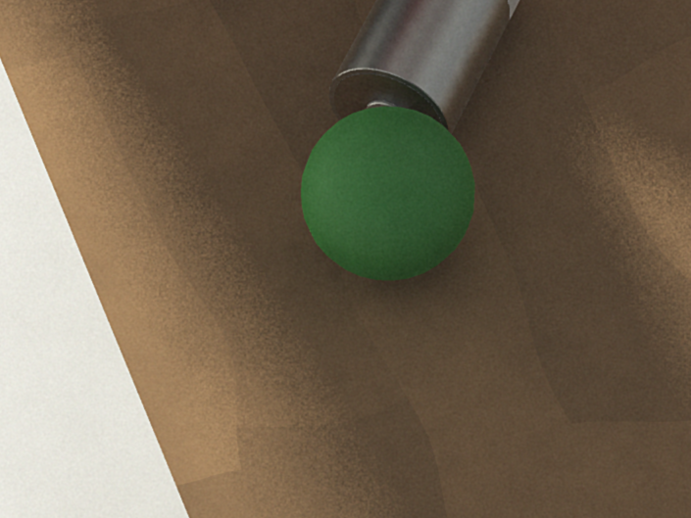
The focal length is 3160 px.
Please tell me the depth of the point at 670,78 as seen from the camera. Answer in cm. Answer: 82.5
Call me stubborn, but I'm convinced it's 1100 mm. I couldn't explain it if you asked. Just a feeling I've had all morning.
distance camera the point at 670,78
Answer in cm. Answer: 82.5
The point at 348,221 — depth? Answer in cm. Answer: 75.9
